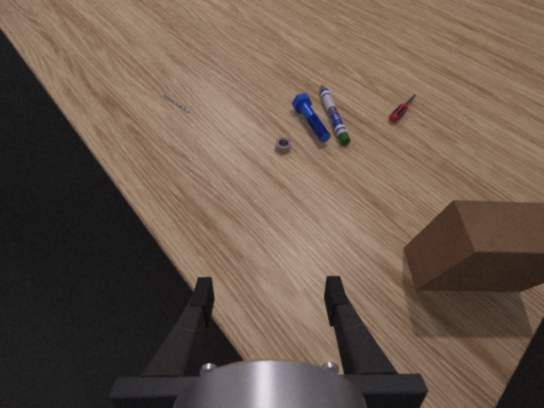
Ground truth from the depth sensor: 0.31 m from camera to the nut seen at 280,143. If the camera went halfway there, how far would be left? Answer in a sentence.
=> Going by the figure you gave, it's 0.155 m.
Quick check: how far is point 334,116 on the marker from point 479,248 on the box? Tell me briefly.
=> 0.209 m
